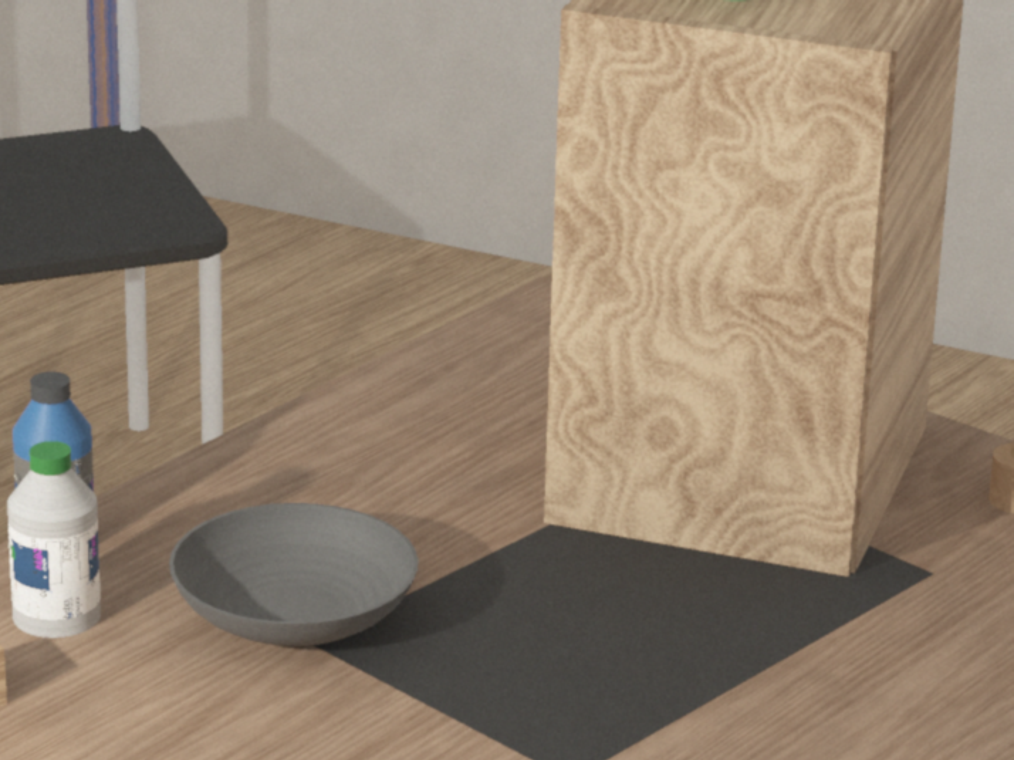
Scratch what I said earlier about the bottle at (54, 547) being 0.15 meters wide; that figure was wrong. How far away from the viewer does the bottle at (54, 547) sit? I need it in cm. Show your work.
True size ≈ 6.3 cm
Opposite edges: (9, 541), (97, 537)
Apparent size = sqrt((97 - 9)^2 + (541 - 537)^2) = 88 px
Focal length ≈ 3370 px
Distance = focal length * true size / apparent size = 3370 * 6.3 / 88 = 241.3 cm
